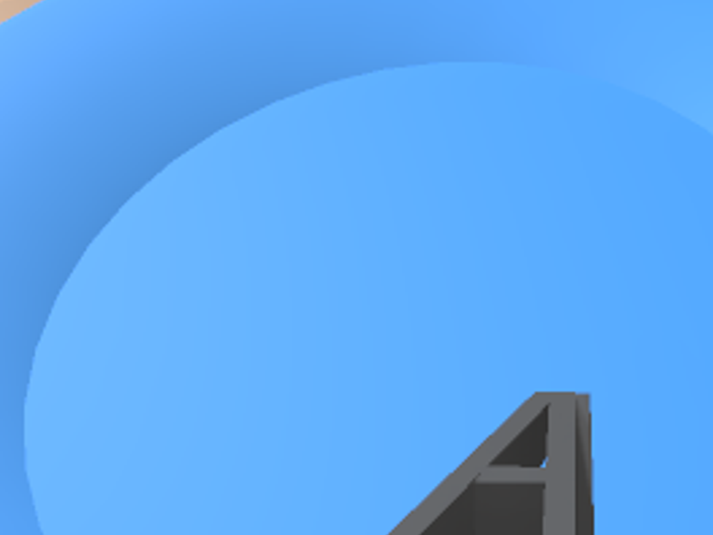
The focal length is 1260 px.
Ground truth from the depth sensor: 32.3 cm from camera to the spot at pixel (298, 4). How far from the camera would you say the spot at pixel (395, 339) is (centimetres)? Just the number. 26
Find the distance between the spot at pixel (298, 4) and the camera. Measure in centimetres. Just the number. 32.3
